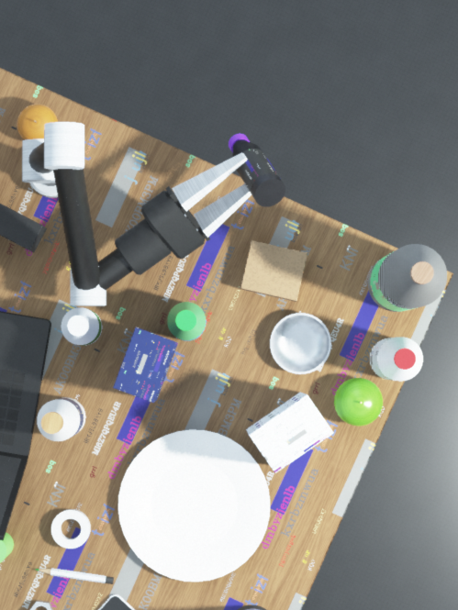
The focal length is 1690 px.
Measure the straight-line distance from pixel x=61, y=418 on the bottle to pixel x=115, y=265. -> 0.26 m
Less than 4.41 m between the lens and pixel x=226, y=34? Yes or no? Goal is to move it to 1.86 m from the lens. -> Yes
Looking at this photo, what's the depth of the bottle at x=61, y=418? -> 2.33 m
